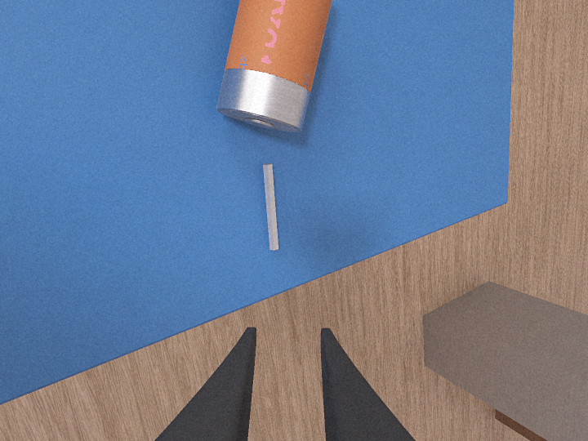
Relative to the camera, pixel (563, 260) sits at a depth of 195.6 cm.
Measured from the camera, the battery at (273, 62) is 14.6 cm away.
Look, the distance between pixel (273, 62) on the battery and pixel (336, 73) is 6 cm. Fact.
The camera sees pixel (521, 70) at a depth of 151.6 cm.
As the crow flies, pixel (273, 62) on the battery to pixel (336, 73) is 6 cm.
